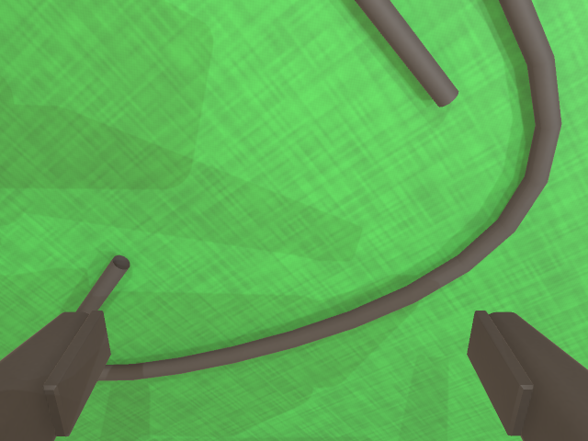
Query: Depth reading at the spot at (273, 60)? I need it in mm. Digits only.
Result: 97
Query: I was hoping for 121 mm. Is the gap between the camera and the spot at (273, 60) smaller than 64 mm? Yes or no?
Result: No.
